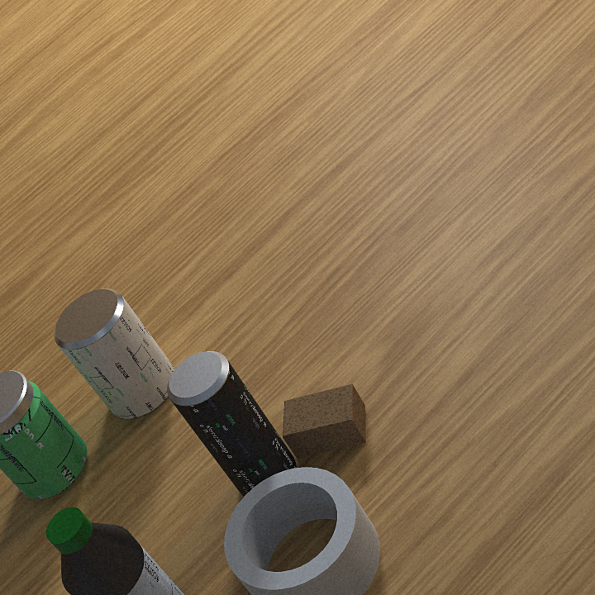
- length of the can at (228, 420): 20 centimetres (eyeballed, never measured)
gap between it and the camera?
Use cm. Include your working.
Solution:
True span ≈ 11.7 cm
Edge pixels: (185, 359), (266, 478)
Span in pixels = √((266 - 185)² + (478 - 359)²) = 144 px
Focal length ≈ 1110 px
Distance = focal length · true span / span in pixels = 1110 · 11.7 / 144 = 90.2 cm
